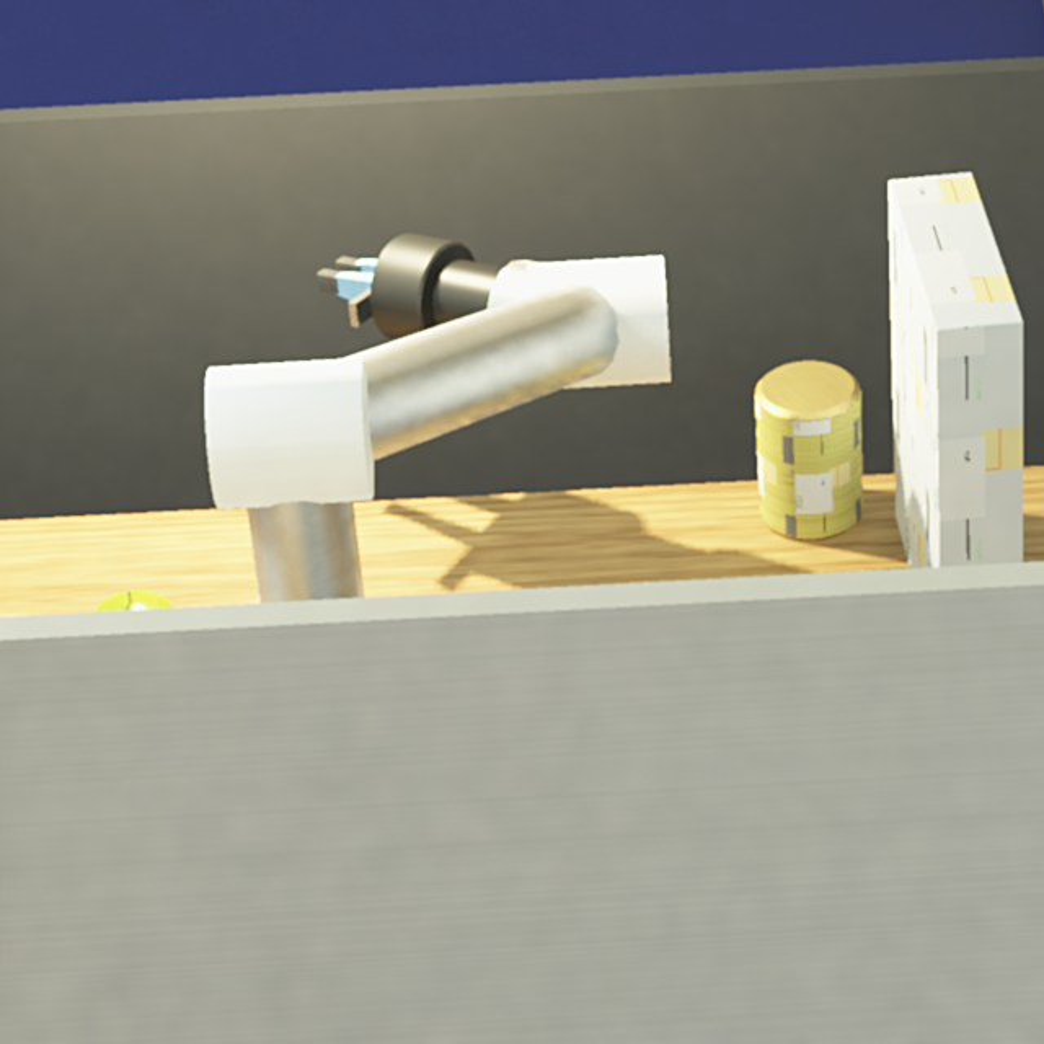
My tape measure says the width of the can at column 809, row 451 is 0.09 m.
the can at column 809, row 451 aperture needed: 0.09 m
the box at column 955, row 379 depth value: 3.38 m
